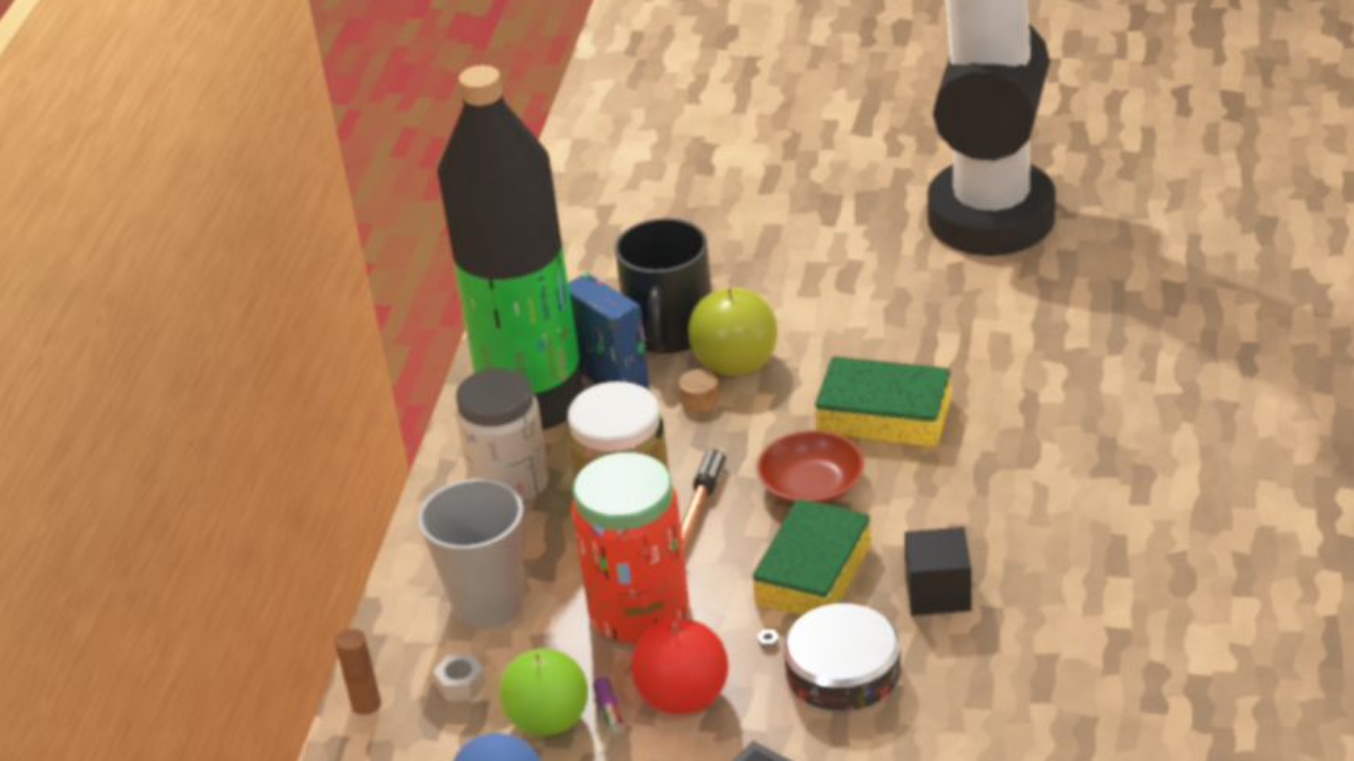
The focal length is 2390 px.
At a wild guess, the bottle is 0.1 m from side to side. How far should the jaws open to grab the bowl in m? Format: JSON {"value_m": 0.09}
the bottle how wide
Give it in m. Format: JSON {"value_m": 0.08}
